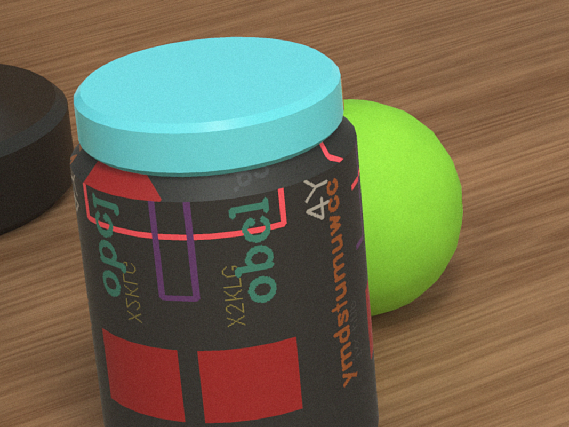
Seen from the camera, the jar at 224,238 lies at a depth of 0.596 metres.
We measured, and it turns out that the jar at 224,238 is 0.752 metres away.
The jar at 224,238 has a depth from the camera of 0.752 metres.
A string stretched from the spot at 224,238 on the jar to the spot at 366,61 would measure 0.491 metres.
